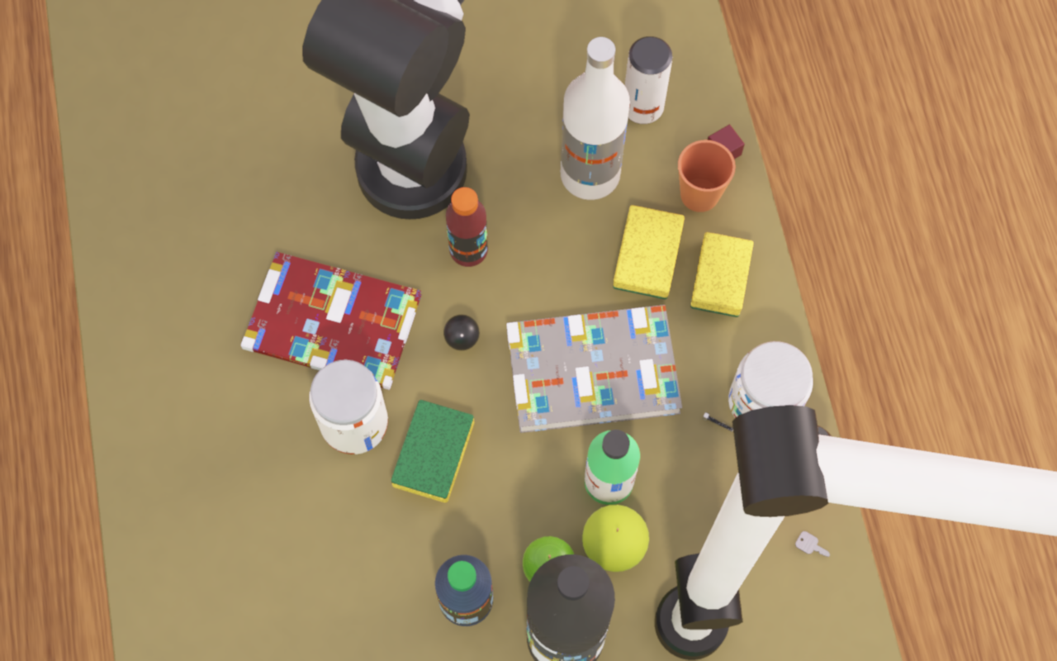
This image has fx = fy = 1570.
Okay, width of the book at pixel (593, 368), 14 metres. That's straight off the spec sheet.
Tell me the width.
It looks closer to 0.14 metres, so I'd double-check that 14 metres.

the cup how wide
about 0.07 metres

